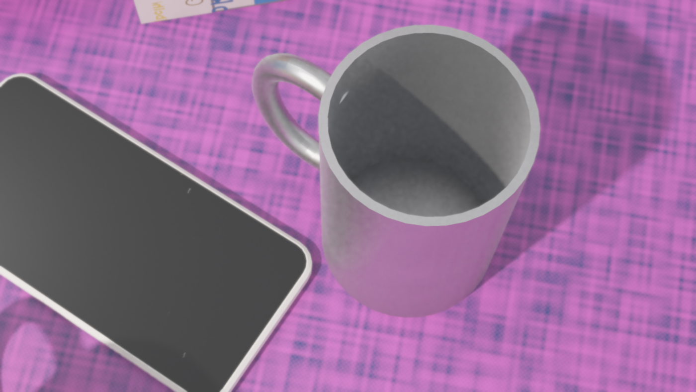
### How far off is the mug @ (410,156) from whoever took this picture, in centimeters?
45.7

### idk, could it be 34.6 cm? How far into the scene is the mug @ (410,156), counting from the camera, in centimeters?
45.7

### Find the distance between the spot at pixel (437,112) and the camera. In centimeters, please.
41.5

